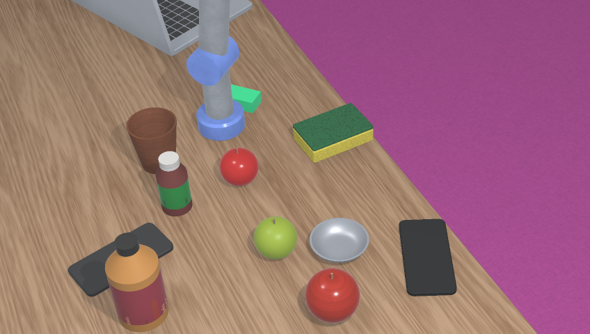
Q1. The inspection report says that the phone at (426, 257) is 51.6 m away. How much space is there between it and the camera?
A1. 51.6 m can't be right. It looks like about 51.6 inches.

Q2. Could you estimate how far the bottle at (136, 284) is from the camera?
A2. Approx. 46.5 inches.

